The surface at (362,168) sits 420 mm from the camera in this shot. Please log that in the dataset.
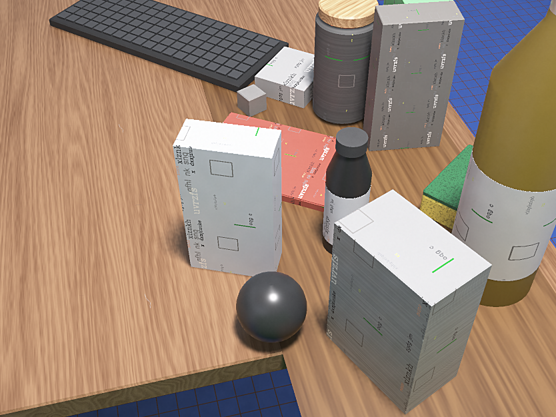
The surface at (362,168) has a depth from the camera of 420 mm.
